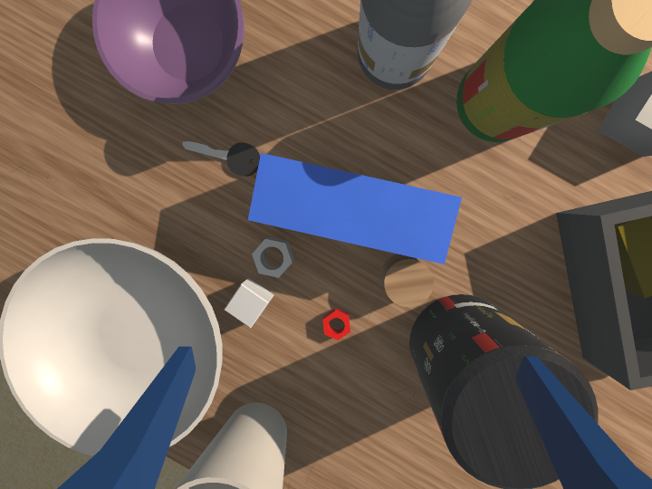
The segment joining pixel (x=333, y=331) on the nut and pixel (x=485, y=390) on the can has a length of 128 mm.
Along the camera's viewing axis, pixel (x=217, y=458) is 232 mm out.
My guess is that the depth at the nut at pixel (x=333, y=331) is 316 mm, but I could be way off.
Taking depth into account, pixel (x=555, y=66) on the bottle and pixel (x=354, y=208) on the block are 115 mm apart.
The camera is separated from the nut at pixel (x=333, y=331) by 294 mm.
